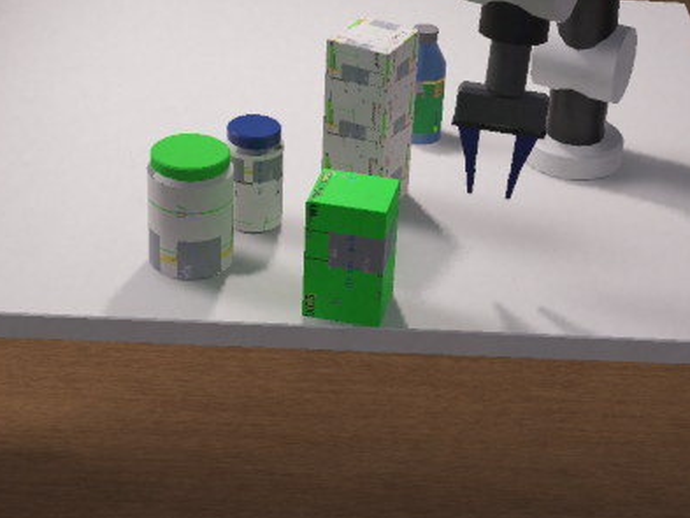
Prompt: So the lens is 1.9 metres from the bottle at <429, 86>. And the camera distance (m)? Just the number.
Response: 1.9

